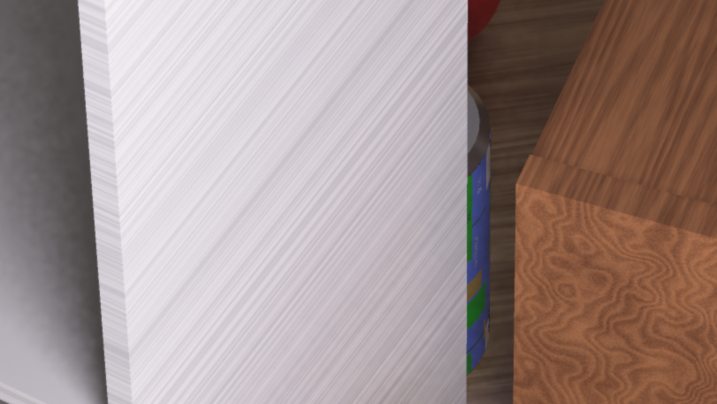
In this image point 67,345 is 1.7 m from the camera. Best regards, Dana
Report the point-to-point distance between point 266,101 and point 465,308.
0.25 m
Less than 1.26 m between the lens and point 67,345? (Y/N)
N
